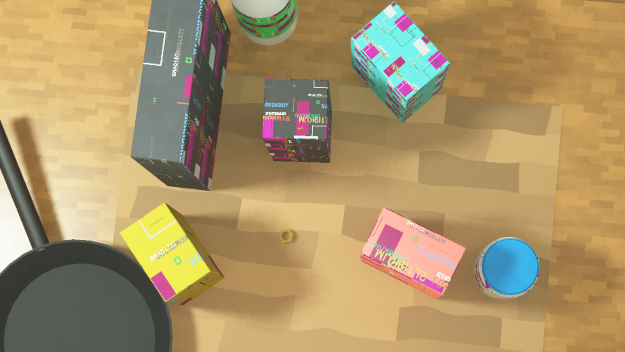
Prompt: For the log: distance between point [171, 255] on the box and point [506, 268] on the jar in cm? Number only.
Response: 39

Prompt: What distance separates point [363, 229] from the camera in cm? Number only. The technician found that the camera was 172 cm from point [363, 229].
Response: 172

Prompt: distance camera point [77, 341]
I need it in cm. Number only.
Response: 171

